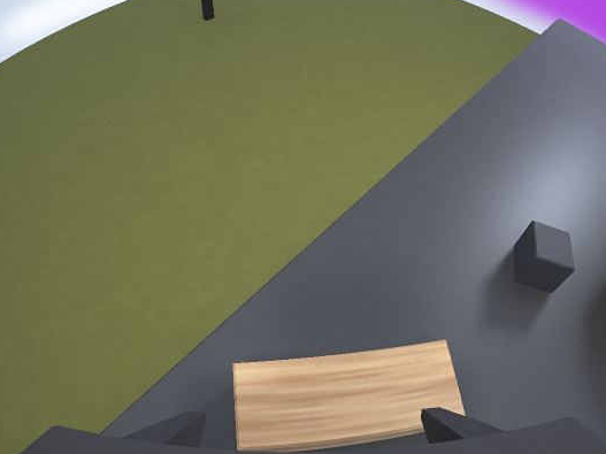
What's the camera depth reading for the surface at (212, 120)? approx. 185.6 centimetres
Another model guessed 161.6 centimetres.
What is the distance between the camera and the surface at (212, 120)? approx. 185.6 centimetres
